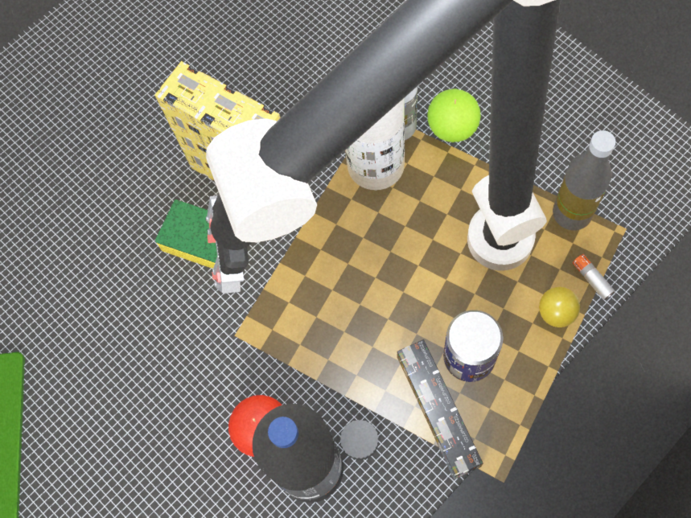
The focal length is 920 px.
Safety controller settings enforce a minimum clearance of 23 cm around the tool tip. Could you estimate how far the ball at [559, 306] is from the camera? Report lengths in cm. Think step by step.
True span ~ 5.5 cm
Edges: (539, 307), (579, 307)
Span in pixels = 579 - 539 = 40 px
Distance = focal length * true span / span in pixels = 920 * 5.5 / 40 = 126.5 cm
